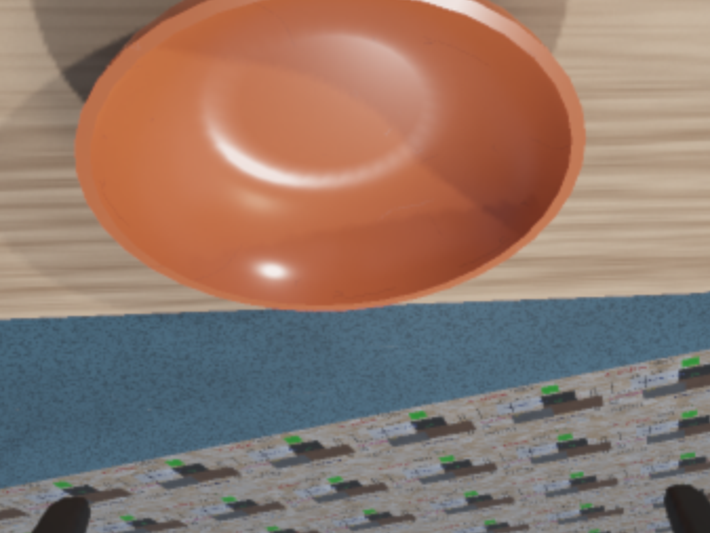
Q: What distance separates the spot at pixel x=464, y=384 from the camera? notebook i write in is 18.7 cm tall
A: 35.2 cm
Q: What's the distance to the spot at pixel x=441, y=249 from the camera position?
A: 23.5 cm
